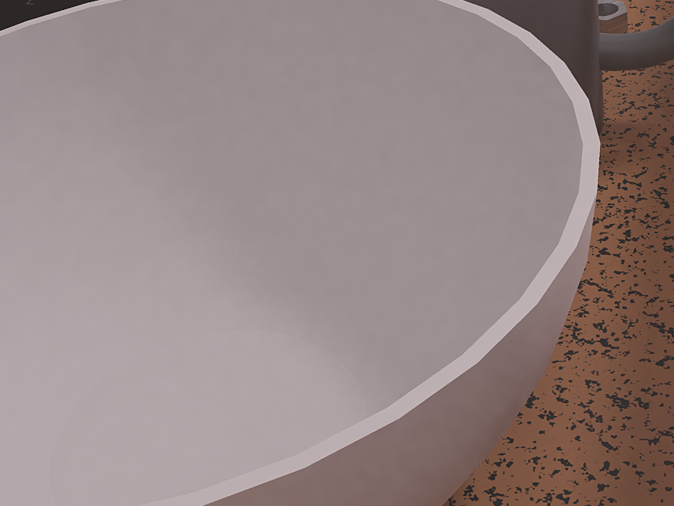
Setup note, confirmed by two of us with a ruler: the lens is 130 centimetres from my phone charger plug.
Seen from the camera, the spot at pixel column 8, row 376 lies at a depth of 30.4 centimetres.
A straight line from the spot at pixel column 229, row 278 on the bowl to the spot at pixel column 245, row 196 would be 2.1 centimetres long.
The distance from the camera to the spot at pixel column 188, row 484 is 27.6 centimetres.
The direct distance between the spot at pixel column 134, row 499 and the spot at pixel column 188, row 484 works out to 1.2 centimetres.
